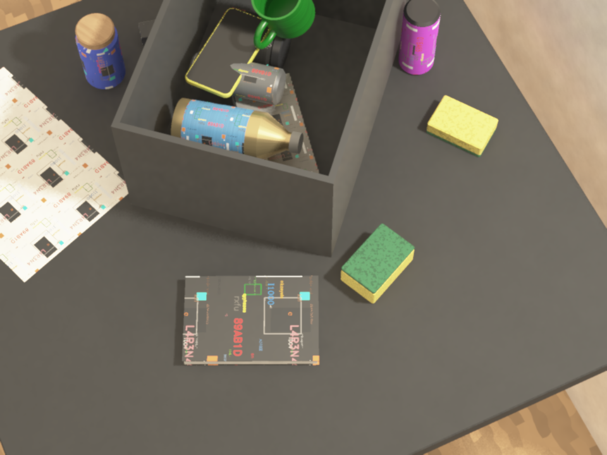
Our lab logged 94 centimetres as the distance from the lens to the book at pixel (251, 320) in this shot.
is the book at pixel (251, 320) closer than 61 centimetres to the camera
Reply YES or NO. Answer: NO
